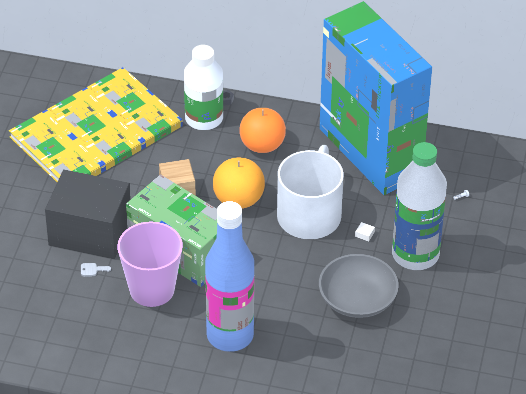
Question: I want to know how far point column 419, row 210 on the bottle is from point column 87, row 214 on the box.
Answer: 0.43 metres.

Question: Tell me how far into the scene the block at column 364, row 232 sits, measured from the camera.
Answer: 2.8 metres.

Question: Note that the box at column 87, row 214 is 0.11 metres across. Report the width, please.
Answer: 0.11 metres.

